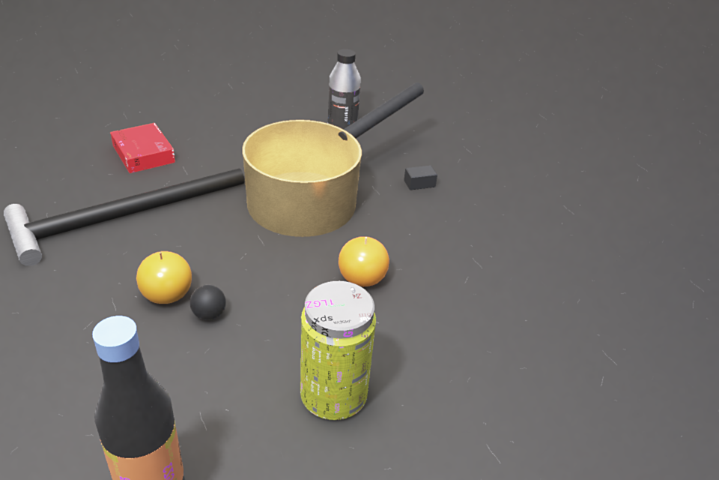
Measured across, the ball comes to 1.6 inches.
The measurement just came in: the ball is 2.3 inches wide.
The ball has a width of 2.3 inches.
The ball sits 43 inches from the camera.
